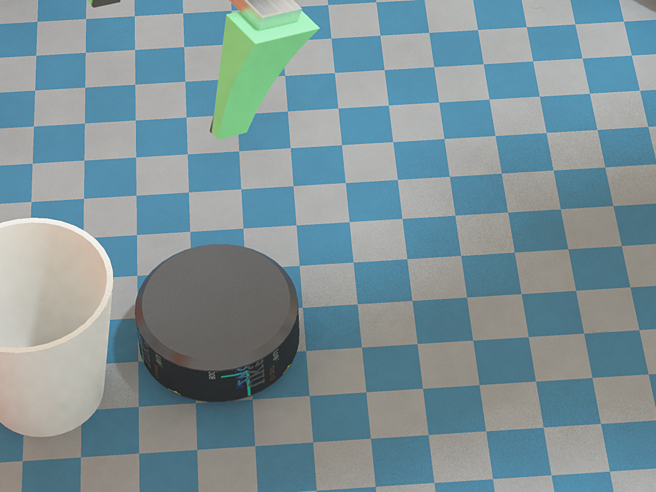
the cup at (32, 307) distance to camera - 1095 mm
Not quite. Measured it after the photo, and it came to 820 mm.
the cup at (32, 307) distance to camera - 820 mm
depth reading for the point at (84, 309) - 812 mm
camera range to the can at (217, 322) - 809 mm
